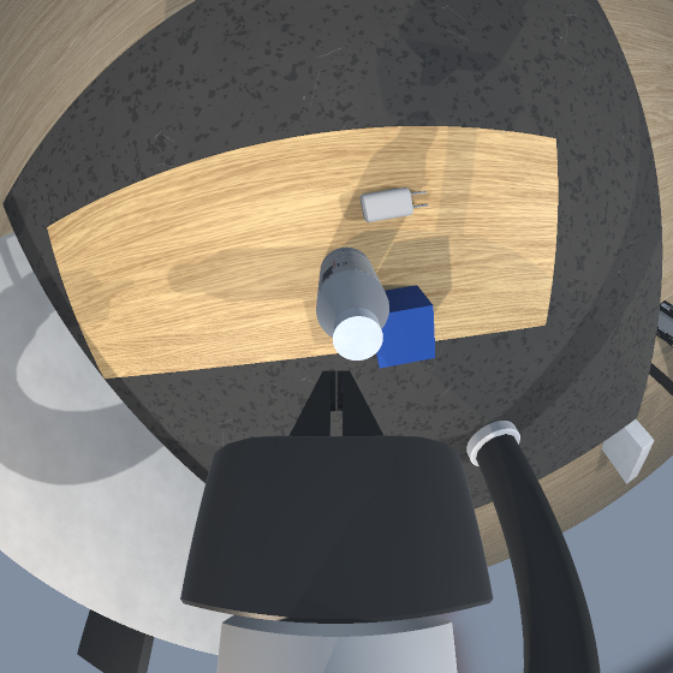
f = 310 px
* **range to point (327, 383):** 13.6 cm
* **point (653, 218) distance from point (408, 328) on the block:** 44.3 cm
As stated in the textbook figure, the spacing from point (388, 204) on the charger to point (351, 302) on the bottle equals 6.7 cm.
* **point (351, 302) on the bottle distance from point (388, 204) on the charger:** 6.7 cm
